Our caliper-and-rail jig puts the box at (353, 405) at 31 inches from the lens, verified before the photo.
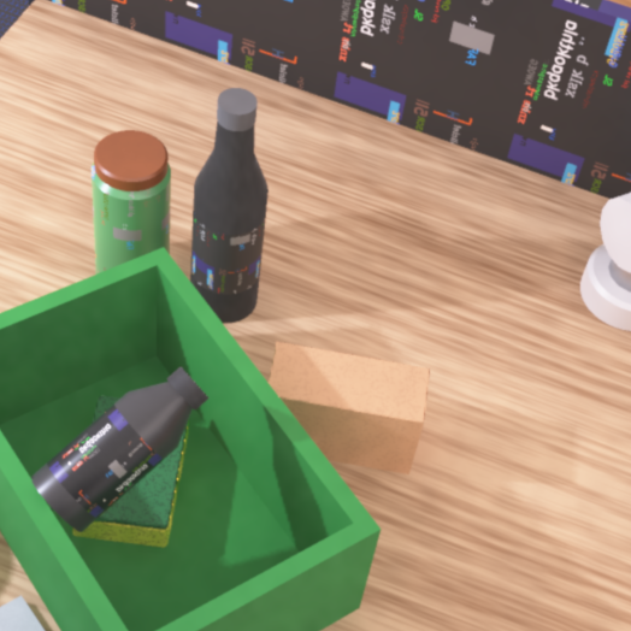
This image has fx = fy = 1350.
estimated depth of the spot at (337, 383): 31.4 inches
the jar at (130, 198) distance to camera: 32.1 inches
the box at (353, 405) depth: 31 inches
